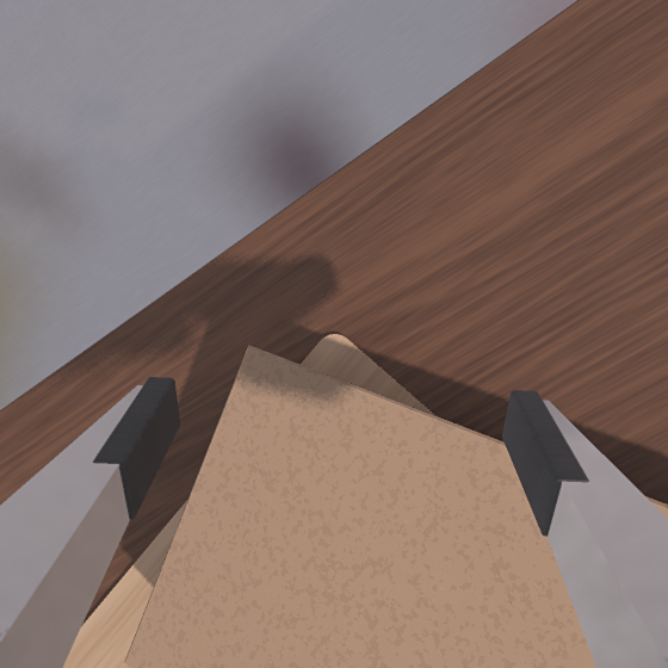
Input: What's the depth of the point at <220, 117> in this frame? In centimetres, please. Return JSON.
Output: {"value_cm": 121}
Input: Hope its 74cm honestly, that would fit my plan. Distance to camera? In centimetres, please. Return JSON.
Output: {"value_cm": 121}
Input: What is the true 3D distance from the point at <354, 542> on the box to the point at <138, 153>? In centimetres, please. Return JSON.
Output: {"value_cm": 130}
